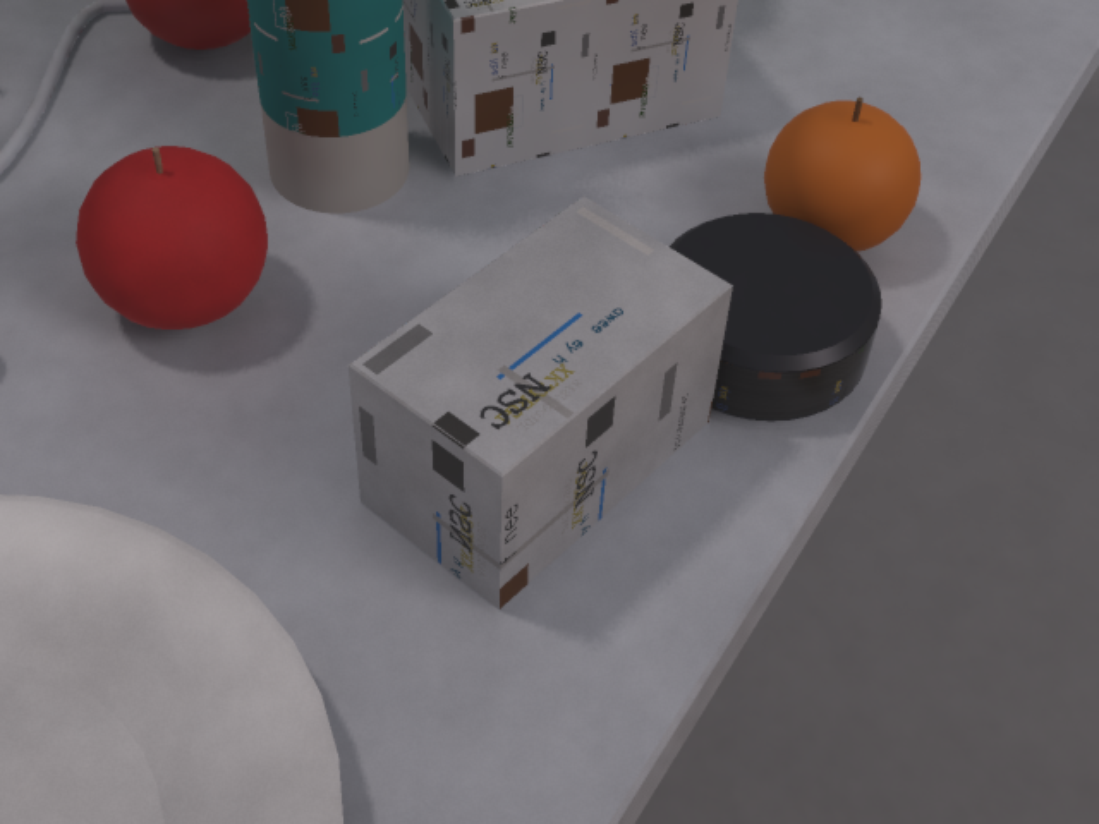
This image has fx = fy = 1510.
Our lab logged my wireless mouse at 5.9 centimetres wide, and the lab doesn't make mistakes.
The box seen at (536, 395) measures 10 centimetres across.
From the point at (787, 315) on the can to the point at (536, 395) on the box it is 13 centimetres.
